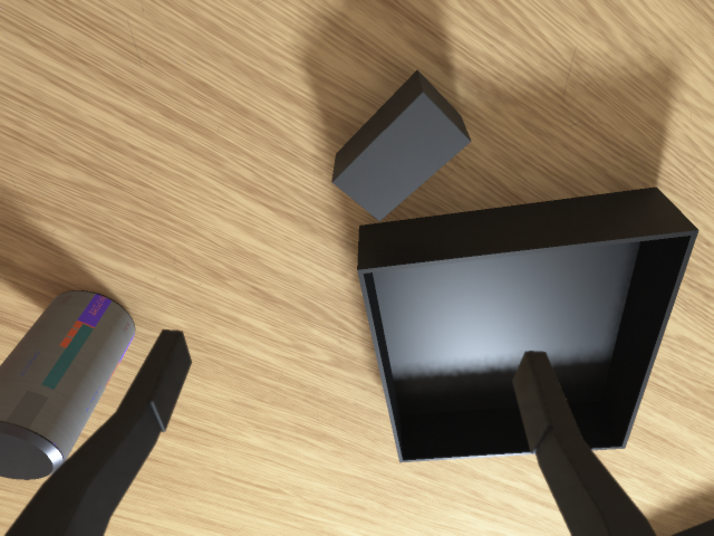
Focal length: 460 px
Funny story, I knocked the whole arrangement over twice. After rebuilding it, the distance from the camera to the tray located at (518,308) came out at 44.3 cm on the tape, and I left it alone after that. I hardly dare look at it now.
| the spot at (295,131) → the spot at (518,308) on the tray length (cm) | 26.4 |
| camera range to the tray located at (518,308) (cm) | 44.3 |
